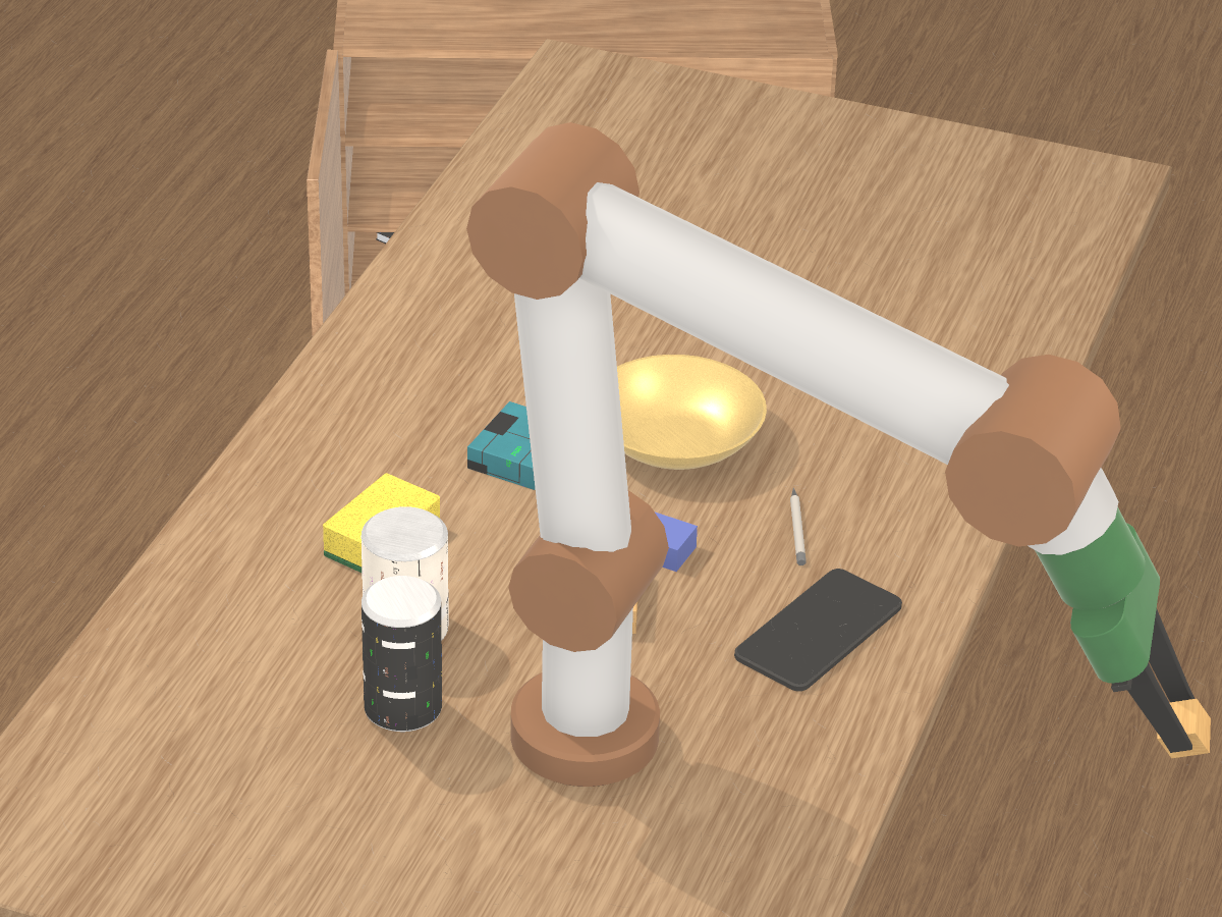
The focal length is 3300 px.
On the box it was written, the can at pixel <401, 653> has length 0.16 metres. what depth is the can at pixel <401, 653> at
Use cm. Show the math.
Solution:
Physical size = 16.0 cm (as stated)
Edge pixels: (401, 576), (401, 731)
Size in pixels = 731 − 576 = 155 px
Distance from the camera = focal length × physical size ÷ size in pixels = 3300 × 16.0 ÷ 155 = 340.6 cm
